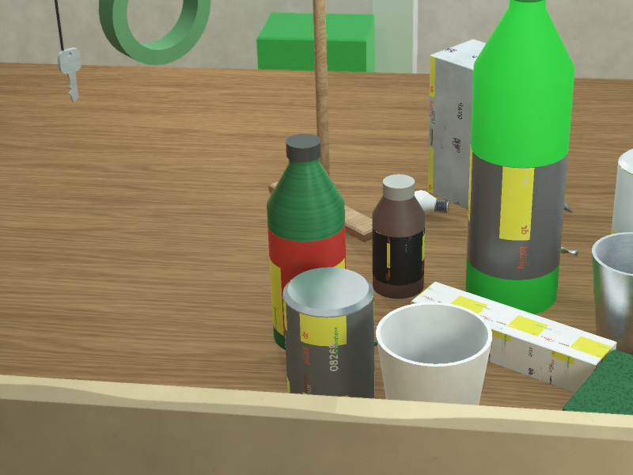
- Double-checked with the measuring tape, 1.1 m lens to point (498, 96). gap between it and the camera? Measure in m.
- 1.1 m
